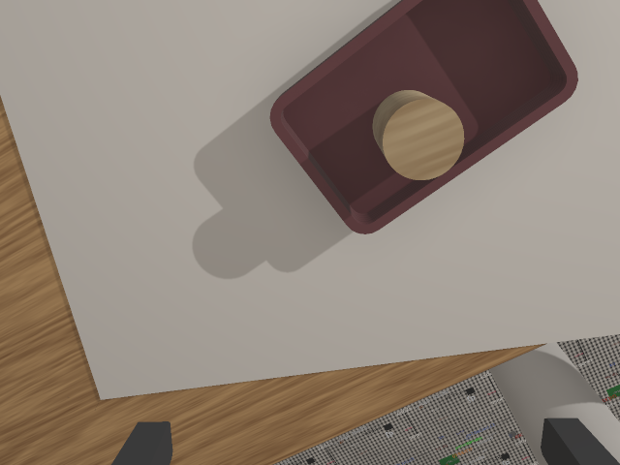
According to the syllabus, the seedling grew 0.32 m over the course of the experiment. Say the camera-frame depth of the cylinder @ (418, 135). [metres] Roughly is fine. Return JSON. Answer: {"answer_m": 0.28}
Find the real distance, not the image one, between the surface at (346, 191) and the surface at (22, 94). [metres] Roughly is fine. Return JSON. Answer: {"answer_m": 0.2}
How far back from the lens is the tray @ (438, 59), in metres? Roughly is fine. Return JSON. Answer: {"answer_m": 0.32}
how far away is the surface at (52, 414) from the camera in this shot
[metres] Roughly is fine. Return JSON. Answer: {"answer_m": 0.41}
